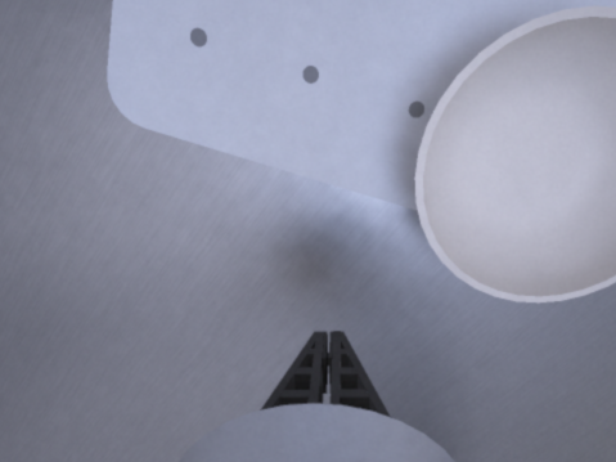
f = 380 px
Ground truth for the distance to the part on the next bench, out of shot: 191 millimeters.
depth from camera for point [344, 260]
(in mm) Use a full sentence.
The camera sees point [344, 260] at a depth of 188 millimeters.

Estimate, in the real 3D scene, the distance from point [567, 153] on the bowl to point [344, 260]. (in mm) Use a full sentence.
A straight line from point [567, 153] on the bowl to point [344, 260] would be 112 millimeters long.

